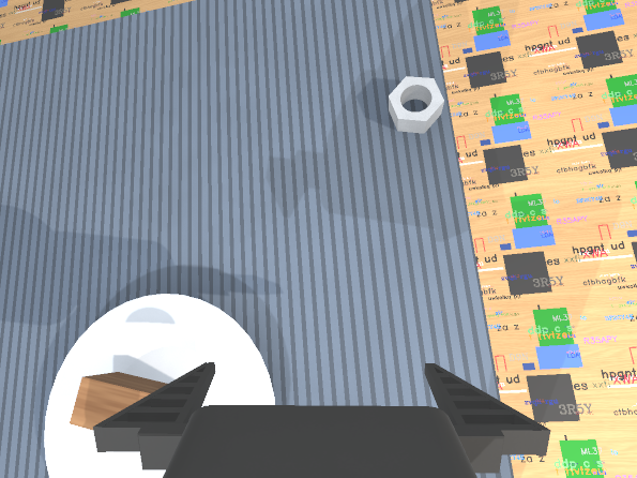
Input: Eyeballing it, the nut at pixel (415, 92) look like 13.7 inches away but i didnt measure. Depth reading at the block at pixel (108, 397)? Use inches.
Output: Around 9.1 inches.
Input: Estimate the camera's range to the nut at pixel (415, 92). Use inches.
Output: Maybe 10.9 inches.
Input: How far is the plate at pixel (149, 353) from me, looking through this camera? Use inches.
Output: The camera is 10.6 inches from the plate at pixel (149, 353).
